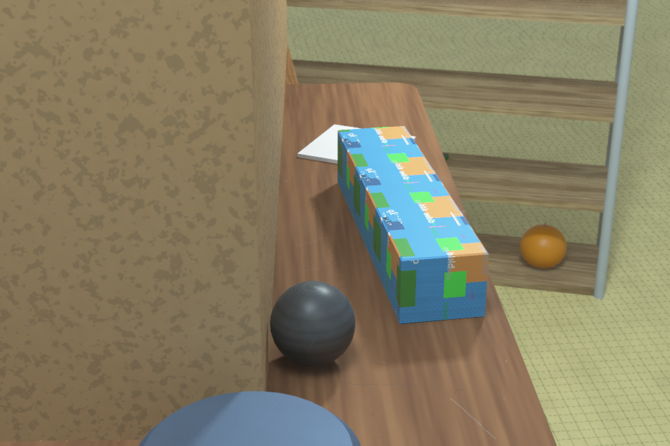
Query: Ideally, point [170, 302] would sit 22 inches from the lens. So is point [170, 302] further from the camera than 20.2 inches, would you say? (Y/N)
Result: N.
